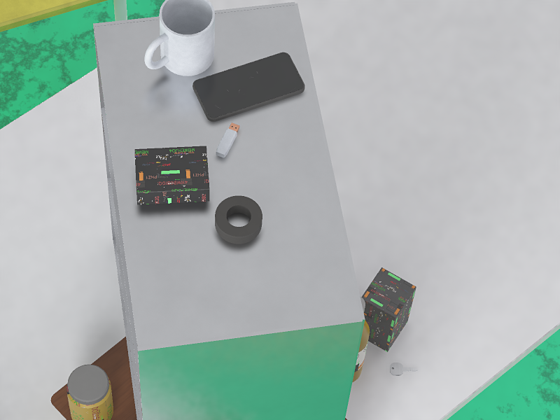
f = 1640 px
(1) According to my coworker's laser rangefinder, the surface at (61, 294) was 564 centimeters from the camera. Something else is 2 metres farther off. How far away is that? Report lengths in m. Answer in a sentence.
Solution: That comes to 7.64 metres.
